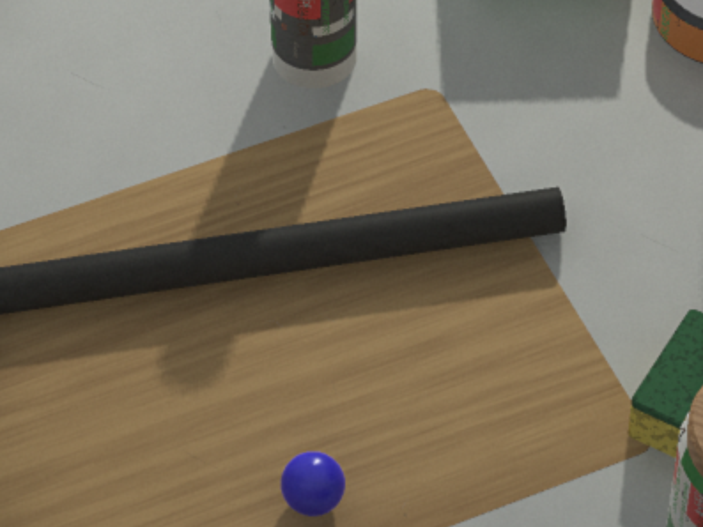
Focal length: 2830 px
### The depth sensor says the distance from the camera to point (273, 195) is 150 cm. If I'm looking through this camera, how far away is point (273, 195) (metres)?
1.5

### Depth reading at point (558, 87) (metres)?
1.55

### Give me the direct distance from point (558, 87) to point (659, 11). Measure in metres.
0.07

